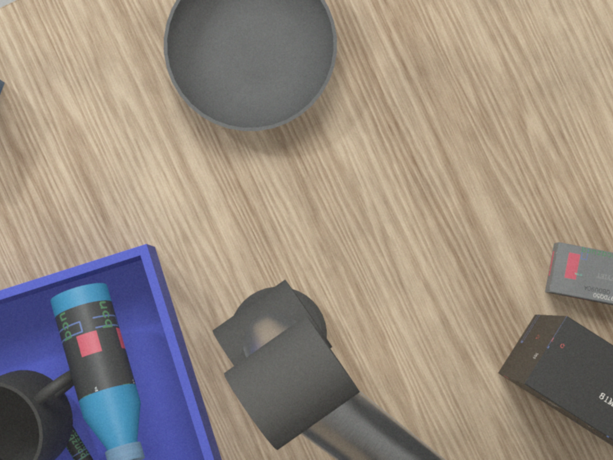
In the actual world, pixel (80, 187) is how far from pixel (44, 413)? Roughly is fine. 21 centimetres.
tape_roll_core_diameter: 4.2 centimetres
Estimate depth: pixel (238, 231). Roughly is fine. 160 centimetres.
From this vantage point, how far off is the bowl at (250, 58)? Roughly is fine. 160 centimetres.
